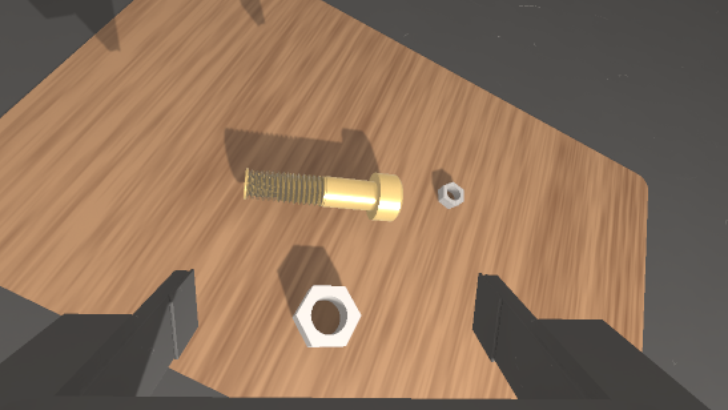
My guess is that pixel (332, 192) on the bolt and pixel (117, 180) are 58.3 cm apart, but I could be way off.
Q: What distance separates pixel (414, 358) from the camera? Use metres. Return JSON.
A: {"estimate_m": 0.236}
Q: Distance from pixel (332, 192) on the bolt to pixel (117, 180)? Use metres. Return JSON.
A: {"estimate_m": 0.128}
